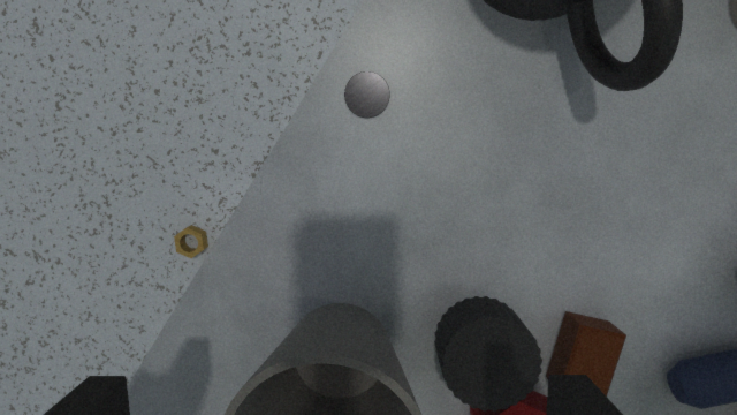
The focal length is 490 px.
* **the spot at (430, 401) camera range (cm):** 24.1
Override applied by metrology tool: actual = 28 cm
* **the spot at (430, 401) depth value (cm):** 28
